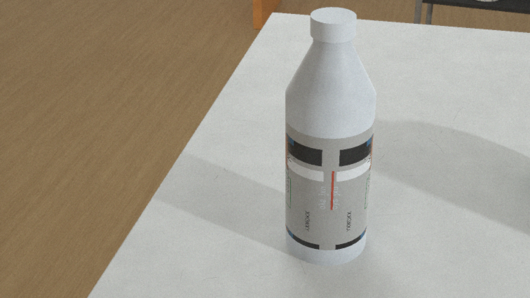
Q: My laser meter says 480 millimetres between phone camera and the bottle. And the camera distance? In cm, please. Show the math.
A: Distance from the camera: about 48.0 cm (from the question)
There's nothing to calculate: the depth is 48.0 cm.
